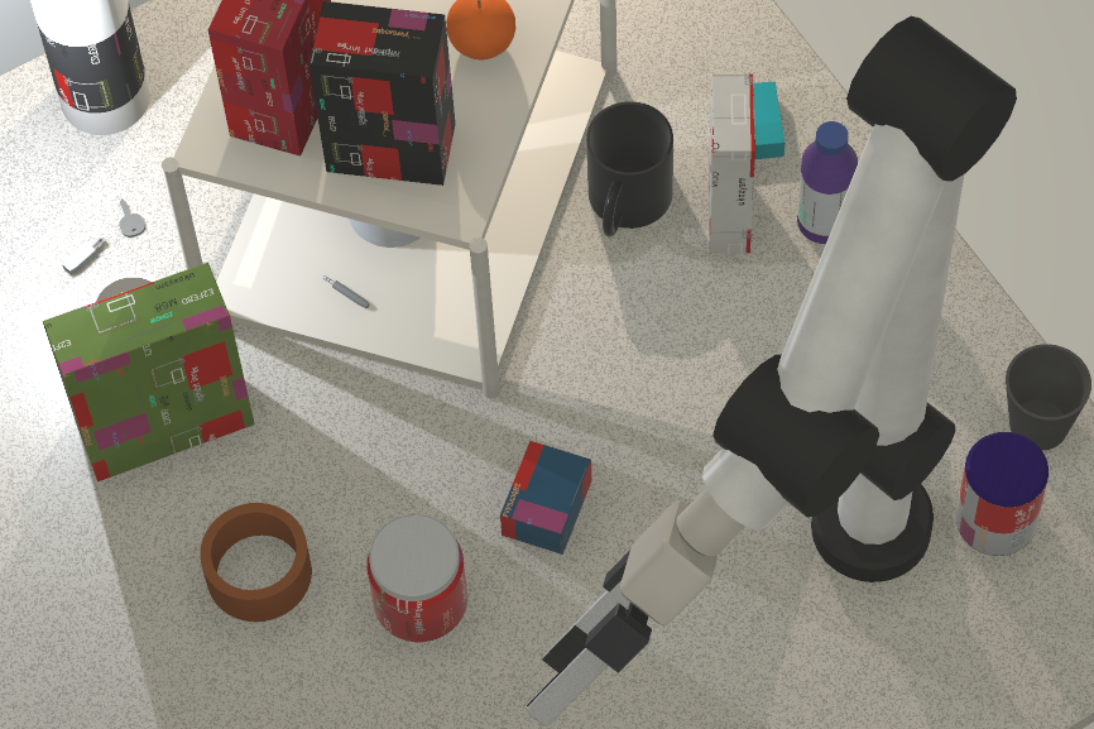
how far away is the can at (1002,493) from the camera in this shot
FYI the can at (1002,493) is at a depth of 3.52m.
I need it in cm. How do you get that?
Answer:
Distance ≈ 352.0 cm, as given
There's nothing to calculate: the depth is 352.0 cm.
